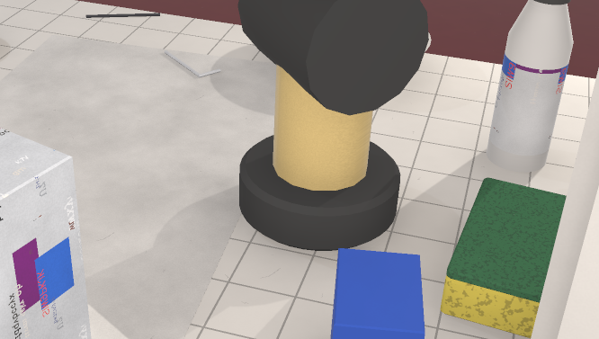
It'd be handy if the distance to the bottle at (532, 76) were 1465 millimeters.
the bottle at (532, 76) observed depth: 641 millimeters
